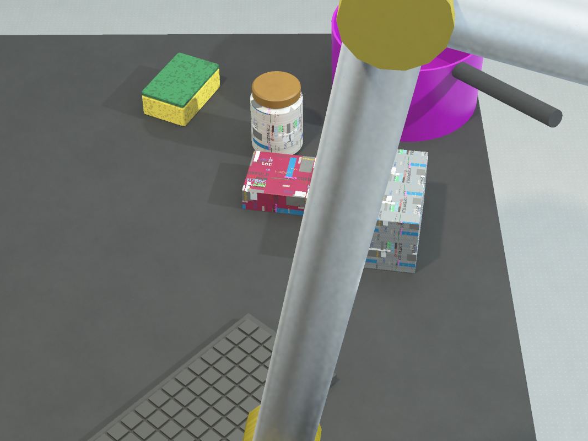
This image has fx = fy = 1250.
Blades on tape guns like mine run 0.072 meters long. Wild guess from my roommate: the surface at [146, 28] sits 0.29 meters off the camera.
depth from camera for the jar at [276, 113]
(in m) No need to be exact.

1.54 meters

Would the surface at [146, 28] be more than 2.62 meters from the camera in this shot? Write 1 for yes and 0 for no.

1

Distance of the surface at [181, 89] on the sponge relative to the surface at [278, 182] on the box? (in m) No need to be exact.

0.22 meters

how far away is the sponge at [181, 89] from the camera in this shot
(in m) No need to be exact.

1.64 meters

